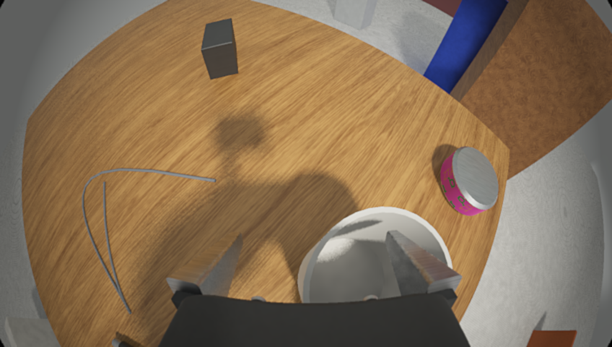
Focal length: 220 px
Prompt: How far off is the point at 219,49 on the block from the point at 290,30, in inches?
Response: Roughly 7.1 inches in a straight line.

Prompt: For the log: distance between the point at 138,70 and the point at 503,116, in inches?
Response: Around 50.5 inches, point to point.

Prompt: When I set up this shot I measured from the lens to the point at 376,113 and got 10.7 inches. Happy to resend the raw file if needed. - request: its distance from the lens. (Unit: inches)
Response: Depth: 10.7 inches.

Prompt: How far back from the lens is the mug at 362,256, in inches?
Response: The depth is 7.5 inches.

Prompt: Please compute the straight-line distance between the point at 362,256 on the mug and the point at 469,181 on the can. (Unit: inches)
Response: Straight line: 5.9 inches.

